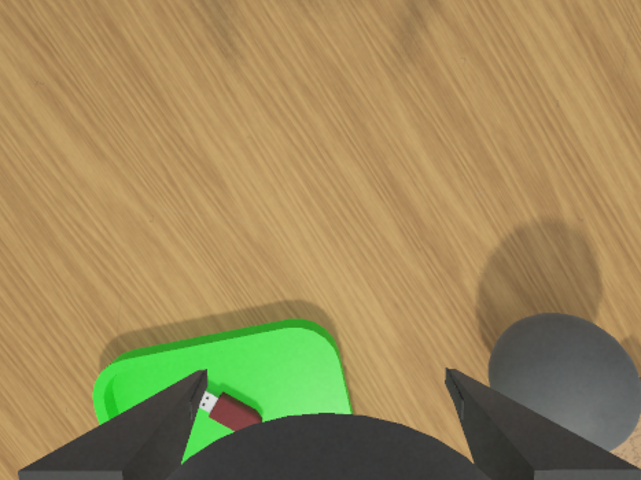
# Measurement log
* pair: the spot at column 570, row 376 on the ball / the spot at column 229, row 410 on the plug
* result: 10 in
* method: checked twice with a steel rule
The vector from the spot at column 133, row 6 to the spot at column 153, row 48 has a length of 1.3 in.
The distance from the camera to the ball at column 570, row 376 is 10.9 in.
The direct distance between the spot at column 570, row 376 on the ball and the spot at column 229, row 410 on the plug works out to 10 in.
